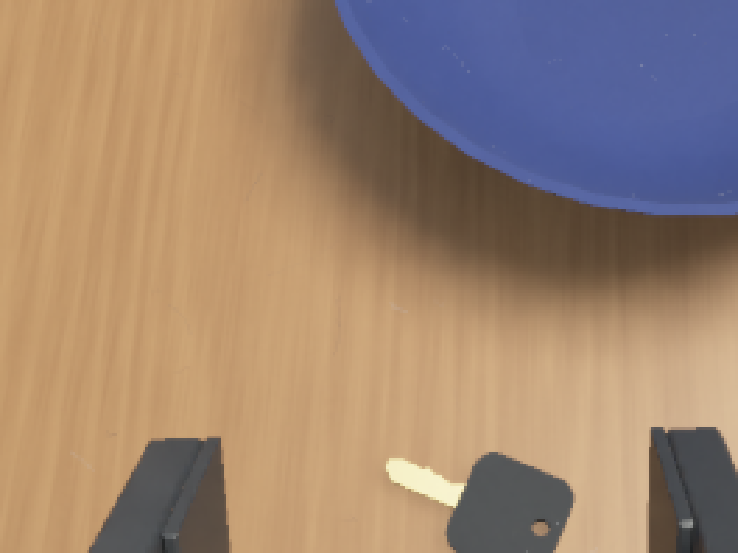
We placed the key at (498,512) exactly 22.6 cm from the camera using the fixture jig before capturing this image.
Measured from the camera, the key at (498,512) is 22.6 cm away.
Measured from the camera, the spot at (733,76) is 25.8 cm away.
